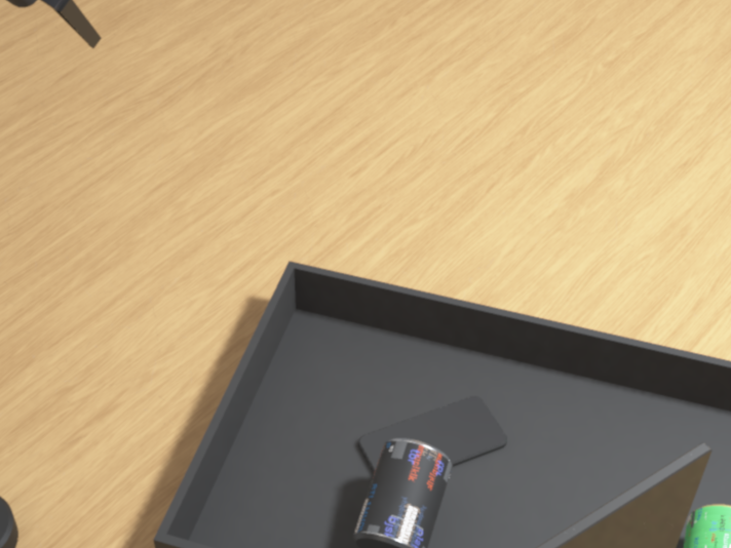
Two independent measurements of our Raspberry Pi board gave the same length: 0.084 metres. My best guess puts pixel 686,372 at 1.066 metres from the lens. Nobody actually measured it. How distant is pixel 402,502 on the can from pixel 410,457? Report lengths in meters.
Roughly 0.048 metres.
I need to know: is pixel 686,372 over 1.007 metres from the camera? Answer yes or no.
yes
